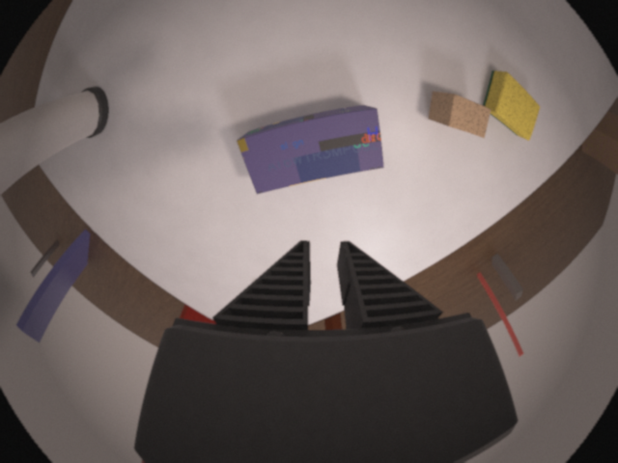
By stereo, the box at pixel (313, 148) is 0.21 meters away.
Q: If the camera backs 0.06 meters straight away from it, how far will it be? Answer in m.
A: 0.27 meters
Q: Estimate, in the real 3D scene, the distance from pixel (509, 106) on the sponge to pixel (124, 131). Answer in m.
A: Approximately 0.581 meters
